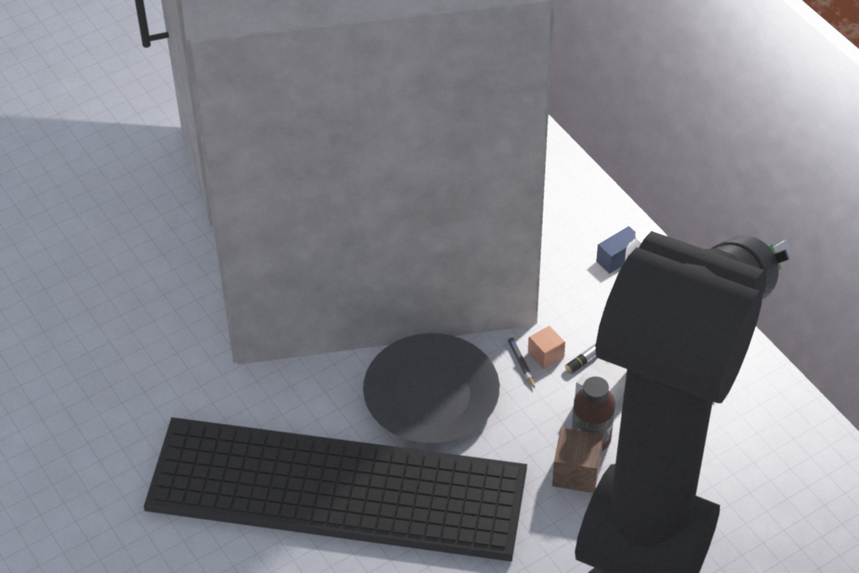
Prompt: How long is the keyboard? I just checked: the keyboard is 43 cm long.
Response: 43 cm

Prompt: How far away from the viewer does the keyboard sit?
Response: approx. 221 cm

